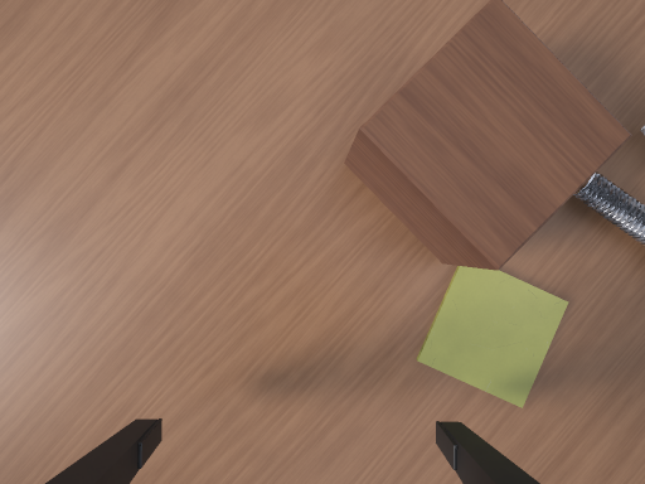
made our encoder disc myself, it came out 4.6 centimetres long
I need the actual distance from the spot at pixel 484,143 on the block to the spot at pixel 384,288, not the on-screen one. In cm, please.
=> 7.2
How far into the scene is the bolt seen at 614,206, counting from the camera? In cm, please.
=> 16.5
